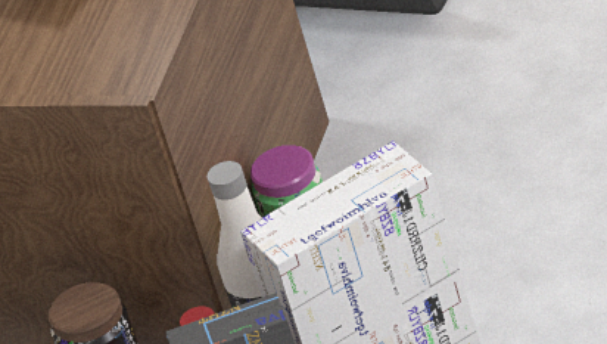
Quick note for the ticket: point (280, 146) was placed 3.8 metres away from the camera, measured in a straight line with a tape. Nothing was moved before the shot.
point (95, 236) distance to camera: 3.71 metres
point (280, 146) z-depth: 3.8 metres
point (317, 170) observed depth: 3.79 metres
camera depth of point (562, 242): 3.78 metres
